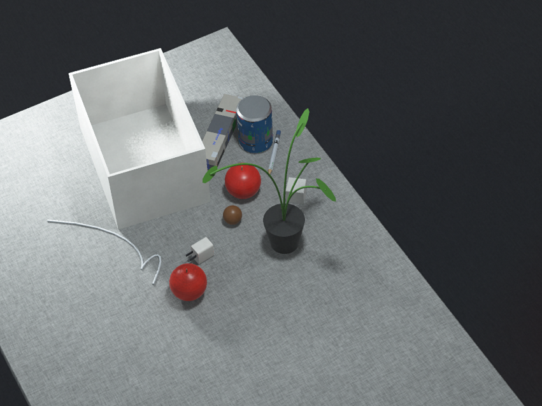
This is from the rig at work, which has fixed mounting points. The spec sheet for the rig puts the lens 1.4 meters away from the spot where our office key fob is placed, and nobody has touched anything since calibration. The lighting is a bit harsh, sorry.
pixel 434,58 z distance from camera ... 4 meters
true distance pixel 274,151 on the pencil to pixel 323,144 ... 1 meter
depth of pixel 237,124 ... 2.9 meters
